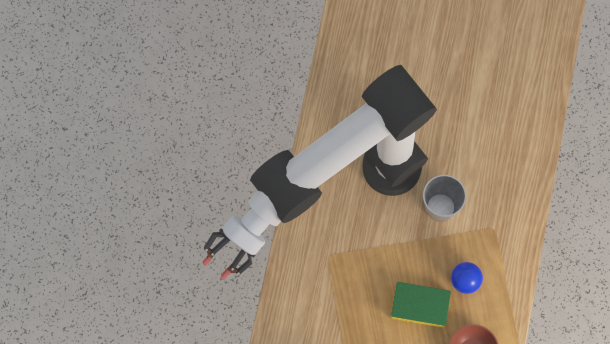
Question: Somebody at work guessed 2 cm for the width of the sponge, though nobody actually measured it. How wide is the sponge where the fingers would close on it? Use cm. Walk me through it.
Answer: Depth ≈ 334.9 cm
Edges: (417, 323), (424, 286)
Size in pixels = sqrt((424 - 417)^2 + (323 - 286)^2) = 38 px
Focal length ≈ 1610 px
Real size = depth * size in pixels / focal length = 334.9 * 38 / 1610 = 7.9 cm
